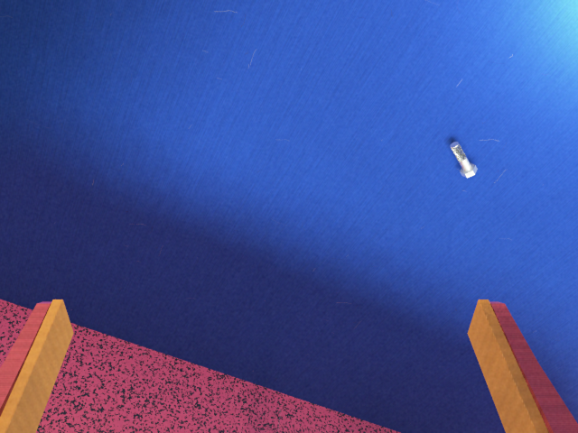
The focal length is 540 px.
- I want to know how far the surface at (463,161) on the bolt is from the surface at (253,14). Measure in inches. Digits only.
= 6.5
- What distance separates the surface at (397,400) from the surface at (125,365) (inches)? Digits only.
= 11
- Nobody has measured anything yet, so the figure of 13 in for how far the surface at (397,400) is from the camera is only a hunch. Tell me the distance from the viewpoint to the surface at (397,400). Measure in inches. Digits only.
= 22.3
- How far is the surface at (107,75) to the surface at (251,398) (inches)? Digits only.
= 13.9
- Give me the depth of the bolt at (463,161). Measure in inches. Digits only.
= 14.3
